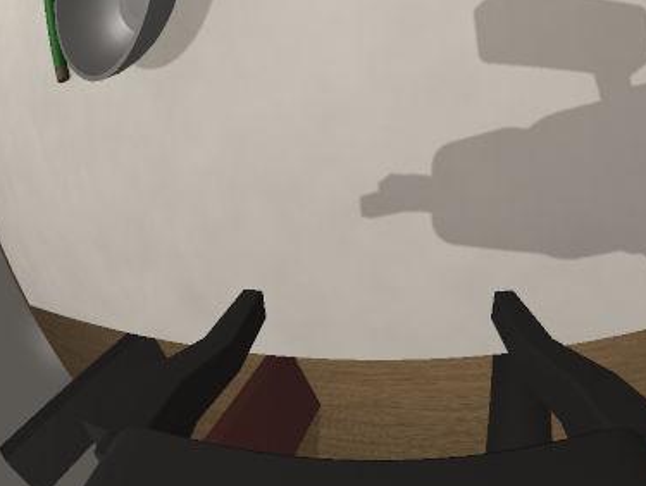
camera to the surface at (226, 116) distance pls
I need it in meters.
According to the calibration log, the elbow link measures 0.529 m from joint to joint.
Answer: approx. 0.185 m
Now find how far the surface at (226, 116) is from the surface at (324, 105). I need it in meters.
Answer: approx. 0.058 m
